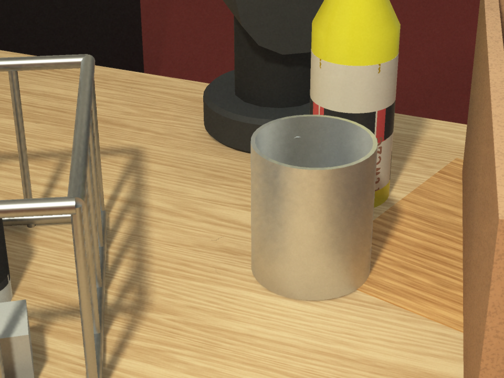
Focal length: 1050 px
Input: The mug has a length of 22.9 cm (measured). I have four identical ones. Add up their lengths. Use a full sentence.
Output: It works out to 91.6 cm.
